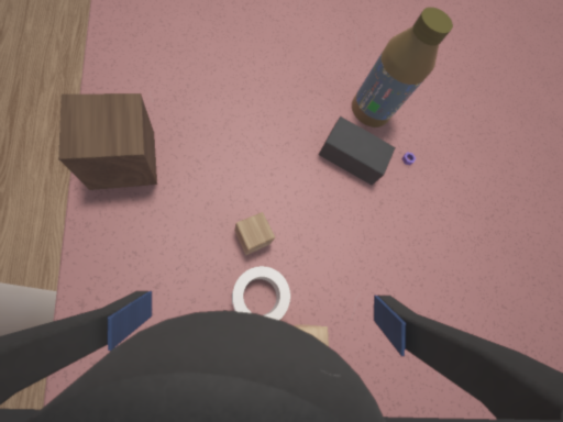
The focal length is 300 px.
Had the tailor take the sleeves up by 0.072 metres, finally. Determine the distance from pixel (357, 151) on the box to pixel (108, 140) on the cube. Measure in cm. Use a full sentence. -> The 3D distance between pixel (357, 151) on the box and pixel (108, 140) on the cube comes to 22.8 cm.
